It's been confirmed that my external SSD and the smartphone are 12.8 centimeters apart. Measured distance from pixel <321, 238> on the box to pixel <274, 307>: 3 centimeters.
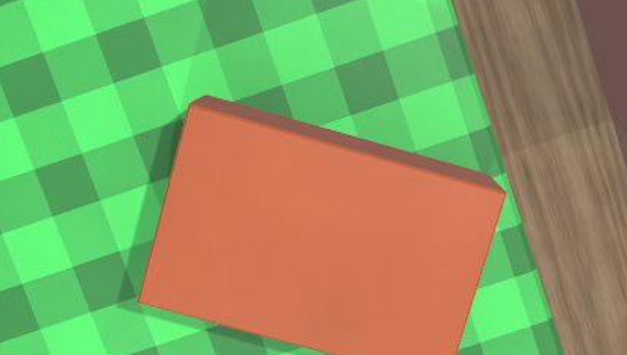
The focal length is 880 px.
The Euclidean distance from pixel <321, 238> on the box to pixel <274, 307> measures 3 centimeters.
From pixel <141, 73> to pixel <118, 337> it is 10.7 centimeters.
